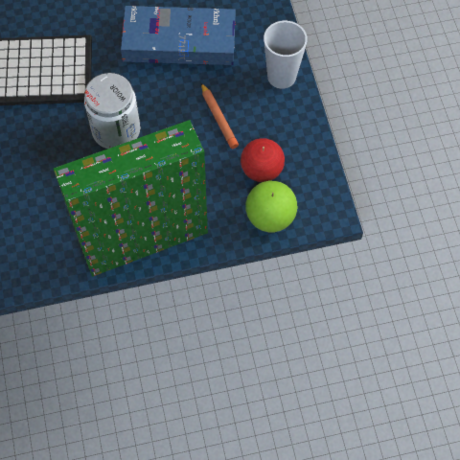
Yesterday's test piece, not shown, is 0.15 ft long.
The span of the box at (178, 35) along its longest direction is 0.6 ft.
